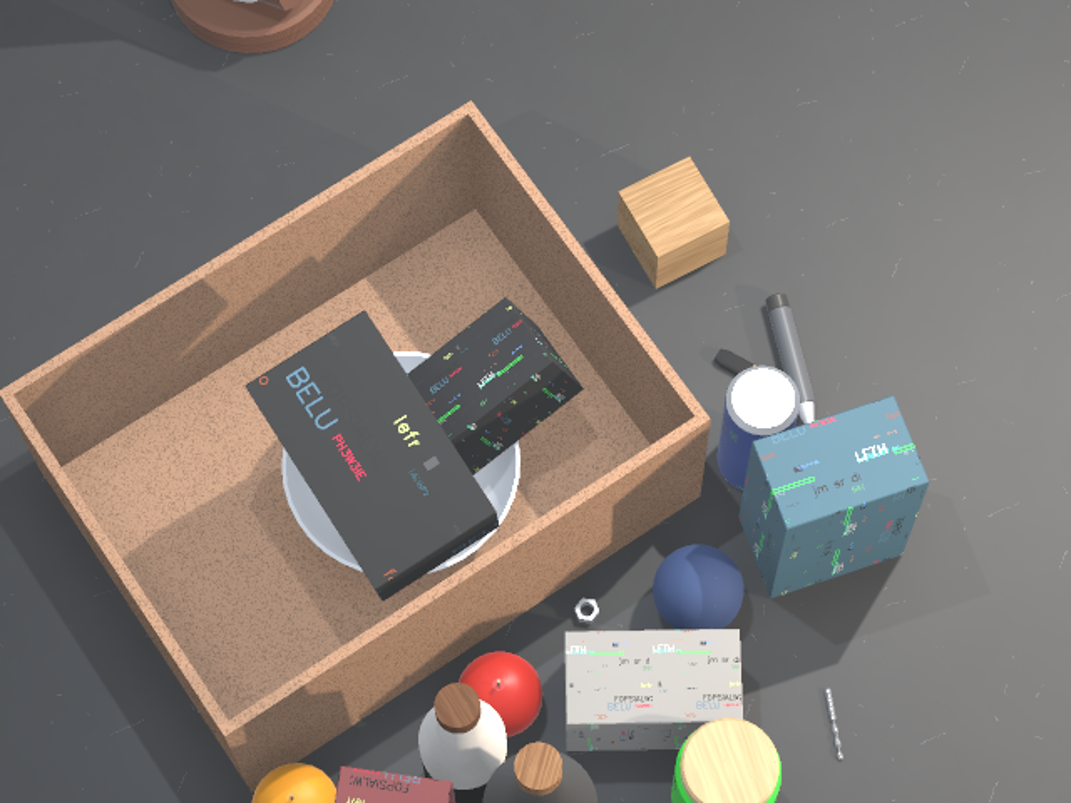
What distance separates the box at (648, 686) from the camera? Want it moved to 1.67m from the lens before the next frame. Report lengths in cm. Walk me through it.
Physical size: about 12.3 cm
Opposite edges: (567, 691), (741, 688)
Apparent size = sqrt((741 - 567)^2 + (691 - 688)^2) = 174 px
Focal length: about 2810 px
Distance from the camera = focal length * physical size / apparent size = 2810 * 12.3 / 174 = 198.6 cm
